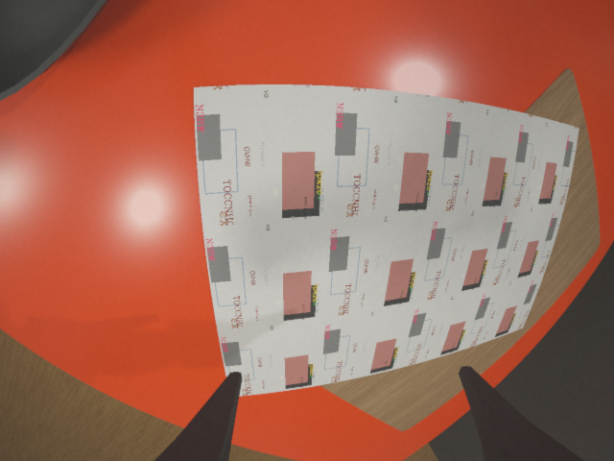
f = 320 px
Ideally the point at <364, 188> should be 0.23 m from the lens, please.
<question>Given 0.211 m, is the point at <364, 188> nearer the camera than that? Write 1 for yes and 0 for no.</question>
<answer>1</answer>
